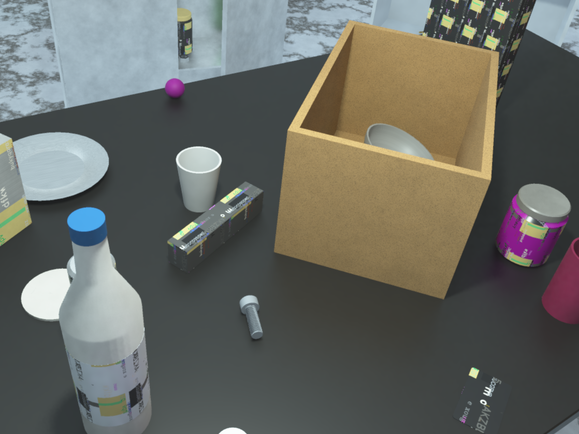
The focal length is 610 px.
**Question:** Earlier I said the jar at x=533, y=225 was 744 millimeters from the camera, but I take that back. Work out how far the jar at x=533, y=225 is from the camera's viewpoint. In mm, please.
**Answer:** 900 millimeters

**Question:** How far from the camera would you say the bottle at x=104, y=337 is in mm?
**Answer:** 555 millimeters

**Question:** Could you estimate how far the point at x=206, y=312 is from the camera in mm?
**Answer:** 828 millimeters

